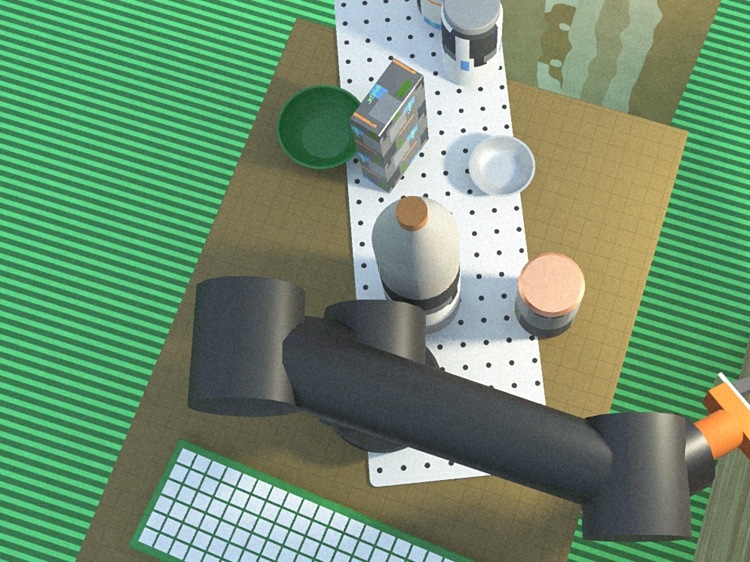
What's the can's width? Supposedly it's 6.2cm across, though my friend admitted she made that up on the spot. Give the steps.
Distance ~ 126.5 cm
Edge pixels: (518, 285), (579, 305)
Span in the image = sqrt((579 - 518)**2 + (305 - 285)**2) = 64 px
Focal length ~ 1150 px
Physical span = distance * span in the image / focal length = 126.5 * 64 / 1150 = 7.0 cm
